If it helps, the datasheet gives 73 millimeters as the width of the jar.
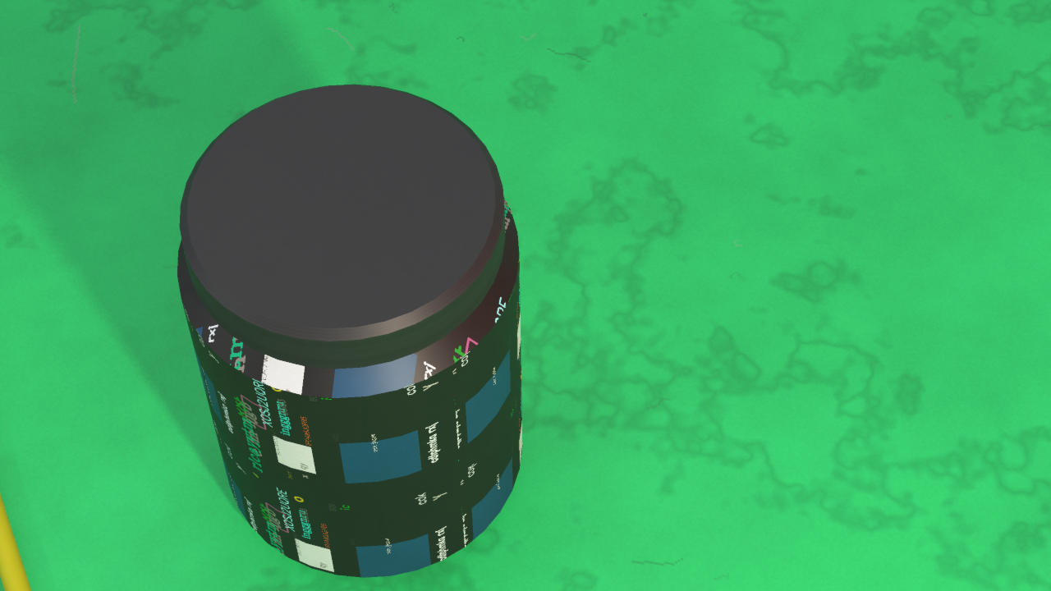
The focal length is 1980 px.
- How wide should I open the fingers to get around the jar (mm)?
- From what you told me, 73 millimeters.
